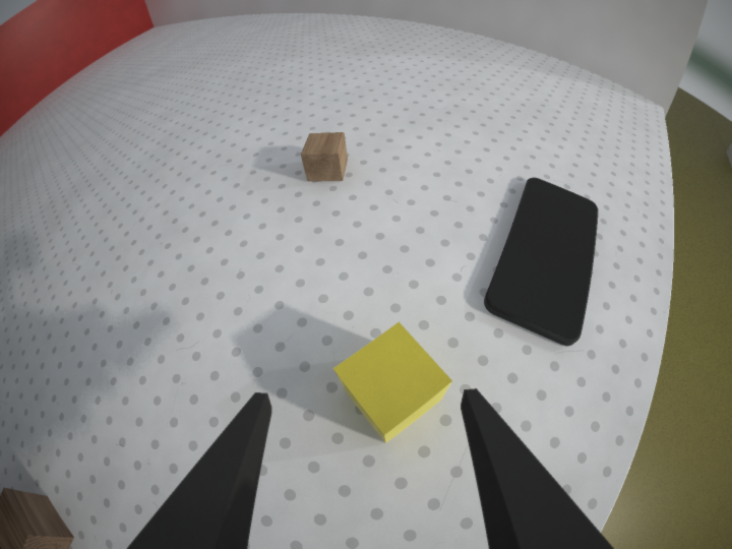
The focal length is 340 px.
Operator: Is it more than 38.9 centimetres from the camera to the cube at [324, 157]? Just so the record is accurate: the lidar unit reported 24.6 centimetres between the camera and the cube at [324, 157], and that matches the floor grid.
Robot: No.
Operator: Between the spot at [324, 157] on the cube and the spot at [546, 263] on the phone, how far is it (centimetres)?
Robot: Approx. 17.5 centimetres.
